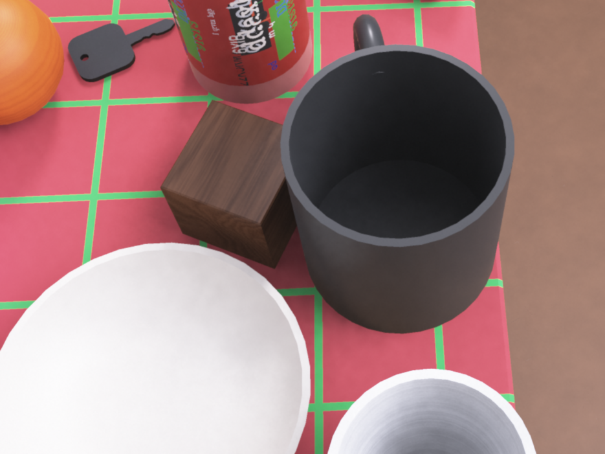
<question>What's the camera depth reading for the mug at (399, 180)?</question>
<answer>Approximately 43.3 cm</answer>
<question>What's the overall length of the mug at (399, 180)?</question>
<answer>Approximately 11.6 cm</answer>
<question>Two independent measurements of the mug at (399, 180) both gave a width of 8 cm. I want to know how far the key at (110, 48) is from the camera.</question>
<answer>Approximately 46.9 cm</answer>
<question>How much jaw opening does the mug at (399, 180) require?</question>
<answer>8 cm</answer>
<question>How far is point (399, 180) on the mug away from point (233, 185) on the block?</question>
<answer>Approximately 8 cm</answer>
